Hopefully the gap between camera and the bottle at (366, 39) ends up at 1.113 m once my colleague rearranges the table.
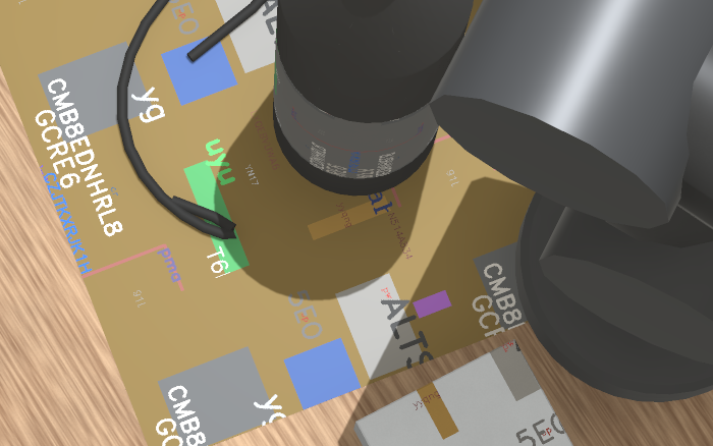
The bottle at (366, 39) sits 1.217 m from the camera.
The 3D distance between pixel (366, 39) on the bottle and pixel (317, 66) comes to 0.039 m.
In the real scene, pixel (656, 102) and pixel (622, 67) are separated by 0.02 m, point to point.
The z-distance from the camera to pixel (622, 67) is 1.093 m.
